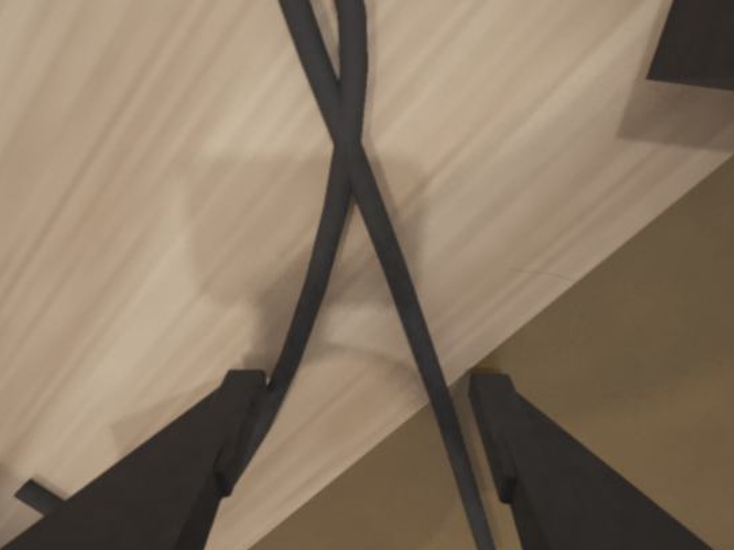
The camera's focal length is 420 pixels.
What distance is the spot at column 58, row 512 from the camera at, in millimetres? Approximately 66 mm.
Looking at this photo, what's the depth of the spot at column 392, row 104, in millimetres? Around 80 mm.
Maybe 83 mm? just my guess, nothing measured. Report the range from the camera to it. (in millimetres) Approximately 80 mm.
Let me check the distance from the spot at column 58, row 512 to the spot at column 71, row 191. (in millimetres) About 61 mm, straight-line.
